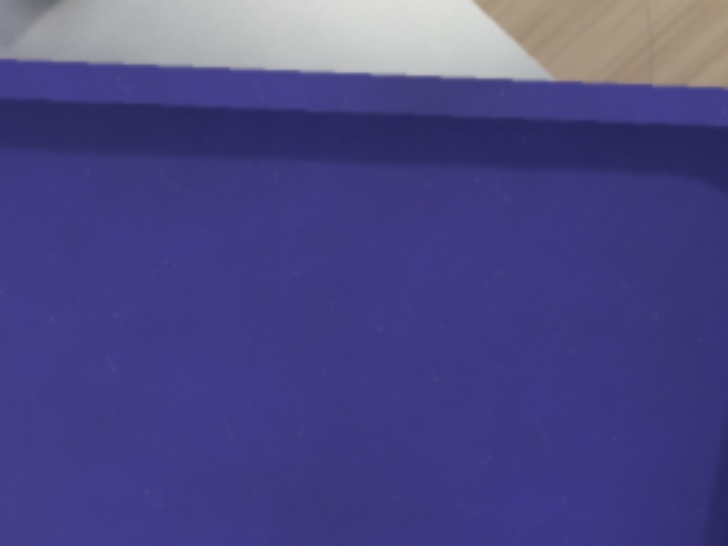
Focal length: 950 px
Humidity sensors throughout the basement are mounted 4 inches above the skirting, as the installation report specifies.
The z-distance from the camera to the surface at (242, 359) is 9 inches.
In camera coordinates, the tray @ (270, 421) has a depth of 9 inches.
